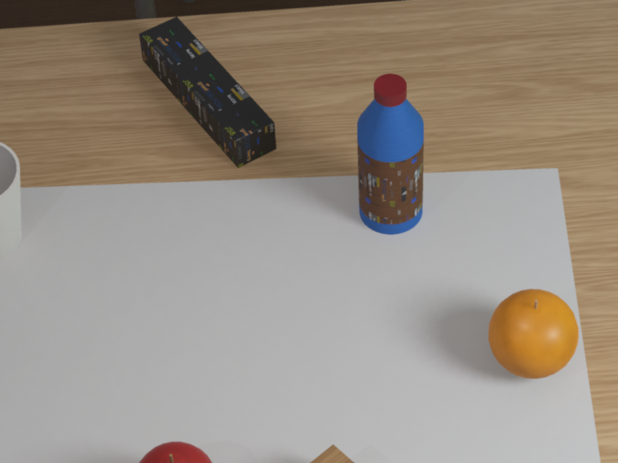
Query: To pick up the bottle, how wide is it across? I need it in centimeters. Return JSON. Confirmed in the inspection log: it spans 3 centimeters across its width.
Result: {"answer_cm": 3}
